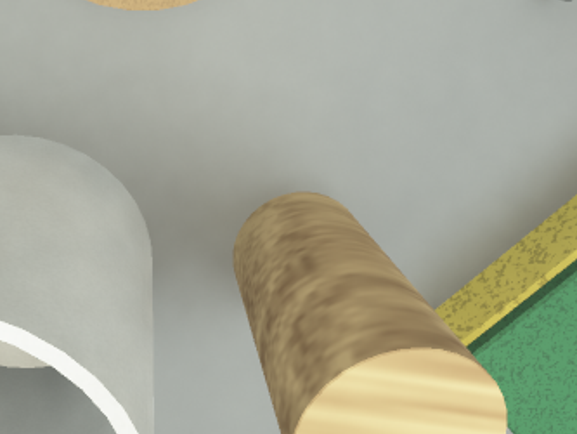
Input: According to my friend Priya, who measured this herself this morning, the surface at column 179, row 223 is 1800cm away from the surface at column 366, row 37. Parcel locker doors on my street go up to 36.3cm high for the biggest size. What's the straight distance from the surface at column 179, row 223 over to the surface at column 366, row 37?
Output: I think there's been a mix-up: it looks like 7.7cm, not 1800cm.
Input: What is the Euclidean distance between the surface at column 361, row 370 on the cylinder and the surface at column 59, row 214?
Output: Approx. 7cm
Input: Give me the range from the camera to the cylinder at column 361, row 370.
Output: Approx. 11.3cm
